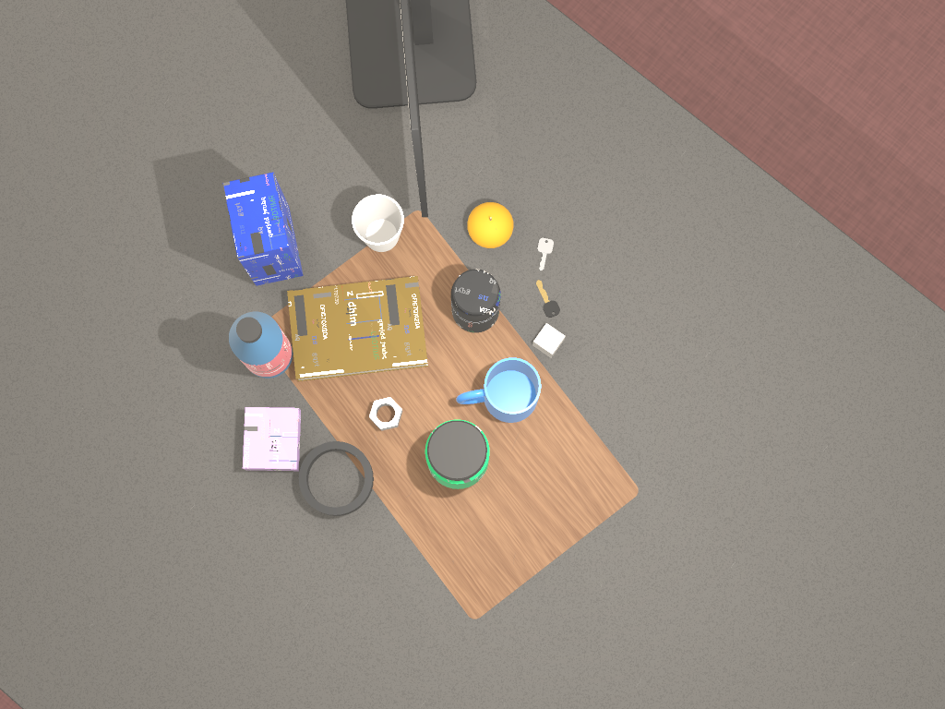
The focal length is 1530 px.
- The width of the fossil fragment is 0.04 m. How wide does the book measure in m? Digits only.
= 0.12
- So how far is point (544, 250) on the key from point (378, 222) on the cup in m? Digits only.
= 0.23
